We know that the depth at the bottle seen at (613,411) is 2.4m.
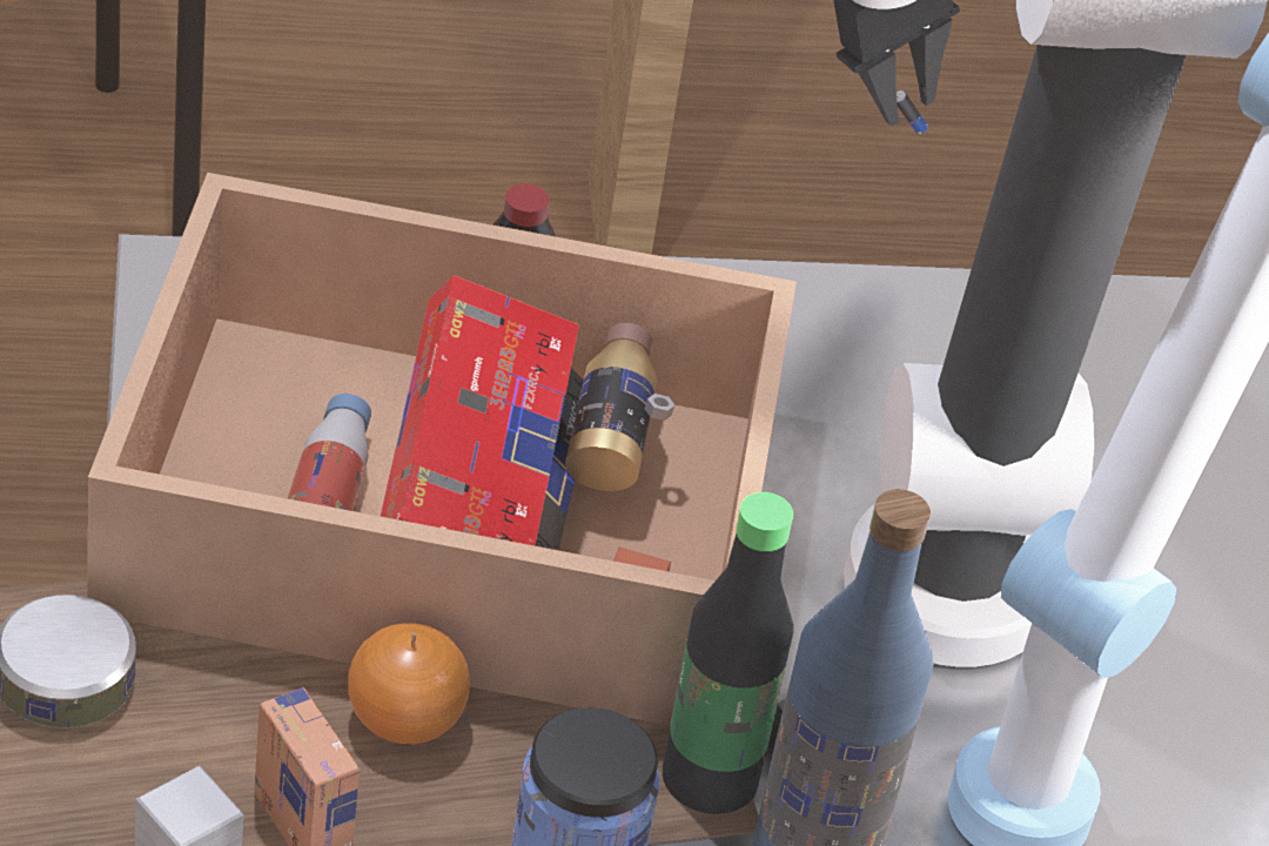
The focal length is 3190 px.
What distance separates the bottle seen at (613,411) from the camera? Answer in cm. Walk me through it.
Distance = 240.0 cm (given)
So the depth is 240.0 cm.
